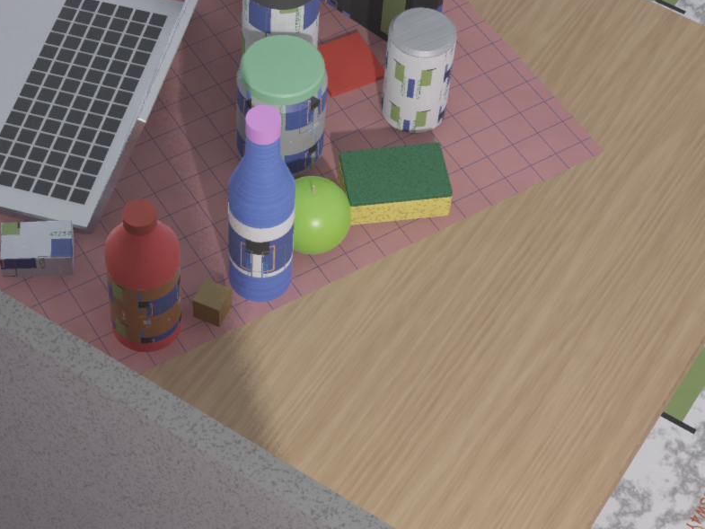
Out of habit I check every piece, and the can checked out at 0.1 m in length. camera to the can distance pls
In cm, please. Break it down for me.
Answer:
Physical size ≈ 10.0 cm, as given
Edges: (410, 132), (425, 8)
Apparent size = √((425 − 410)² + (132 − 8)²) = 125 px
Focal length ≈ 1750 px
Depth = focal length × physical size / apparent size = 1750 × 10.0 / 125 = 140.0 cm
